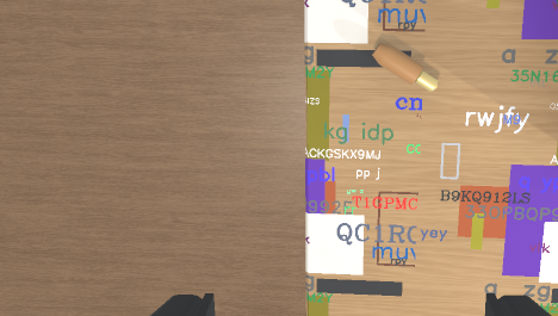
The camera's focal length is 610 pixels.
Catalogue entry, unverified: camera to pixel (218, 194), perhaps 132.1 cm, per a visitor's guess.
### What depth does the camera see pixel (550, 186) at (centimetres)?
38.6 cm

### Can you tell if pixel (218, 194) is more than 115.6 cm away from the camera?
yes

